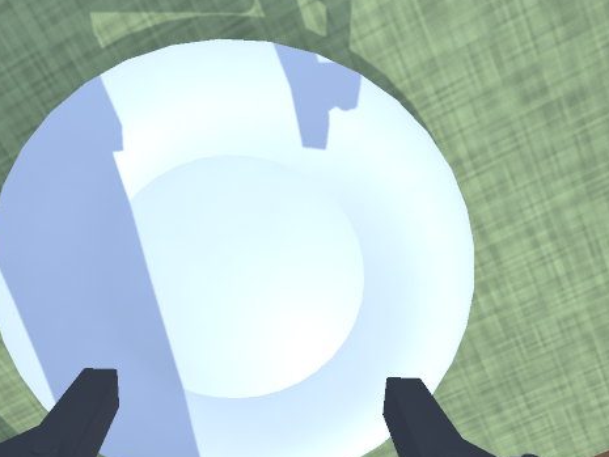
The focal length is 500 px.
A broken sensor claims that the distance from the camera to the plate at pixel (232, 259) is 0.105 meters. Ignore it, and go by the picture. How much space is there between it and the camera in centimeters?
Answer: 22.4 centimetres.
